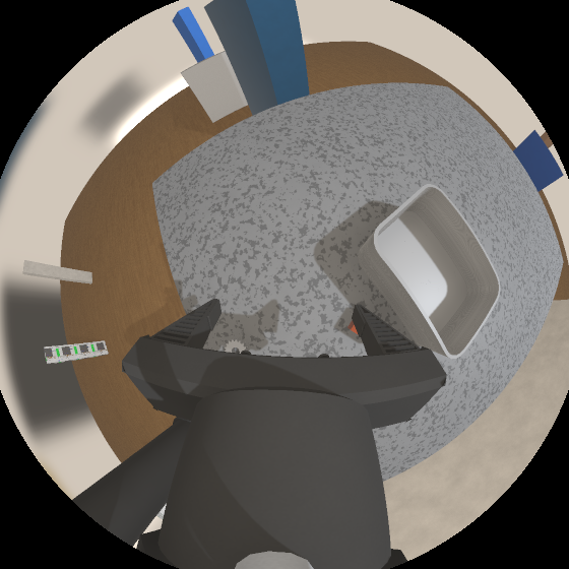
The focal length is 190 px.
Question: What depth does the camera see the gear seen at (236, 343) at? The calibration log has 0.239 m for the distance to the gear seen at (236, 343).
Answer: The depth is 0.239 m.

